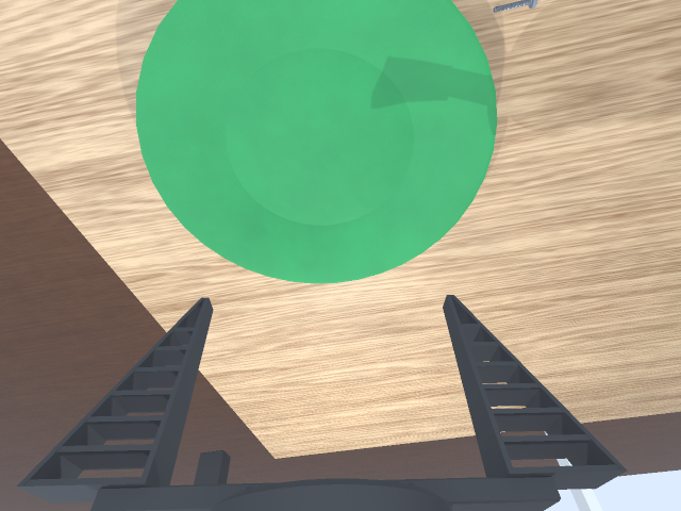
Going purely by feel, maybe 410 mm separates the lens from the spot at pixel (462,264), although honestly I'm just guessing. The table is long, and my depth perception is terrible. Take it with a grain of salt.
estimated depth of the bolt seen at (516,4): 205 mm
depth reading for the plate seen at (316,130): 249 mm
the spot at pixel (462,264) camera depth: 350 mm
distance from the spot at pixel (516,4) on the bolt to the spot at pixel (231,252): 250 mm
